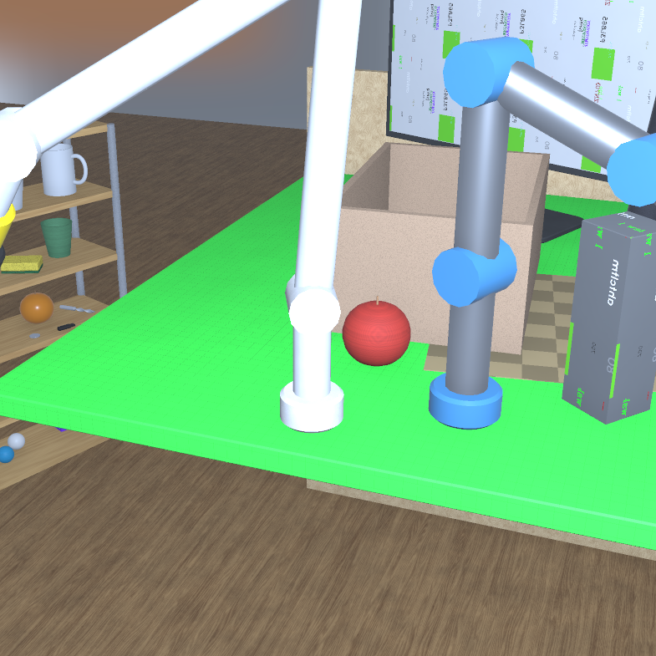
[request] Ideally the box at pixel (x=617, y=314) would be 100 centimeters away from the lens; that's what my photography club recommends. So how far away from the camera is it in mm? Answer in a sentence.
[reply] In camera coordinates, the box at pixel (x=617, y=314) has a depth of 989 millimetres.
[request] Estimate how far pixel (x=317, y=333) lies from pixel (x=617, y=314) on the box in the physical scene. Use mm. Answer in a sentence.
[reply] The vector from pixel (x=617, y=314) on the box to pixel (x=317, y=333) has a length of 312 millimetres.
